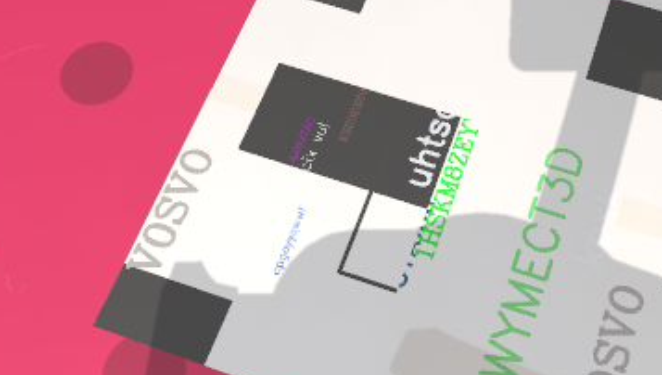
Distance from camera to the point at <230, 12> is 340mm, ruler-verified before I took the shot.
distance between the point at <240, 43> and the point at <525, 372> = 145mm
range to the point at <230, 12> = 340mm
